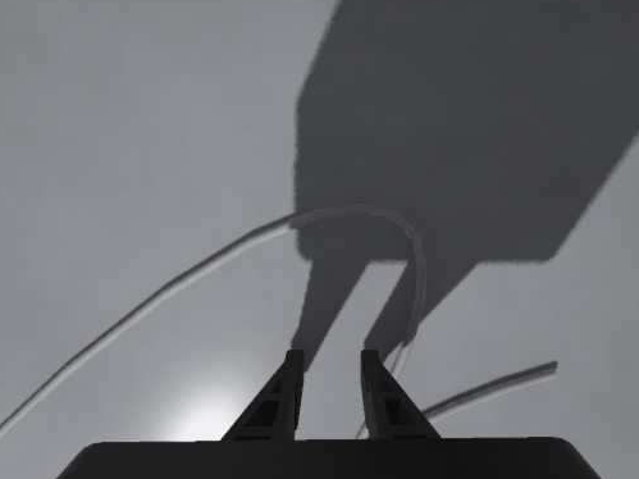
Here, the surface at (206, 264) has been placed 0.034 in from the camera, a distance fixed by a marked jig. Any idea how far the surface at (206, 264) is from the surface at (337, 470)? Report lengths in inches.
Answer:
3.8 in
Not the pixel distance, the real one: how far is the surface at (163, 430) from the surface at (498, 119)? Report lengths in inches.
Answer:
7.2 in
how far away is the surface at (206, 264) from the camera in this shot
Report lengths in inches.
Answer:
That 0.034 in doesn't fit this picture. I'd estimate 5.5 in.
